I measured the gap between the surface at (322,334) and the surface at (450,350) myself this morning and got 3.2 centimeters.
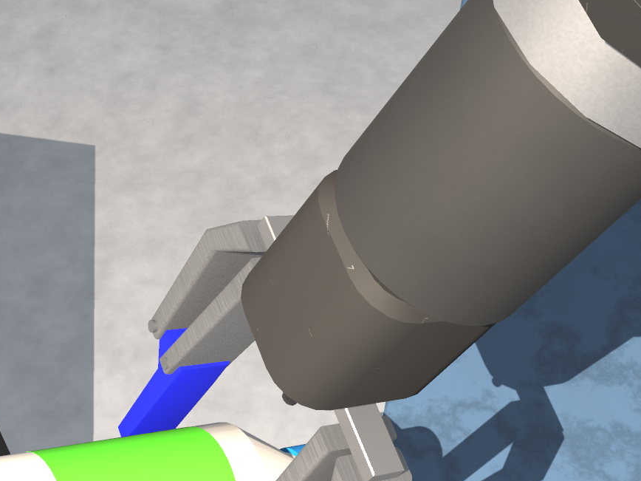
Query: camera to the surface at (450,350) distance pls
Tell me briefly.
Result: It's 25.7 centimeters away.
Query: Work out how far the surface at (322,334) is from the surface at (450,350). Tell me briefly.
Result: 3.2 centimeters, going by the figure you gave.
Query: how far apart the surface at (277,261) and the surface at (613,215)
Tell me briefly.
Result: 7.6 centimeters
